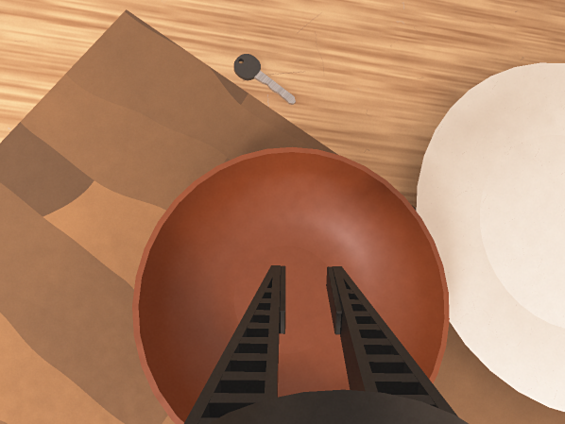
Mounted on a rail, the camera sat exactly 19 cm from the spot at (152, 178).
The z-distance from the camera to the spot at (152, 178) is 19 cm.
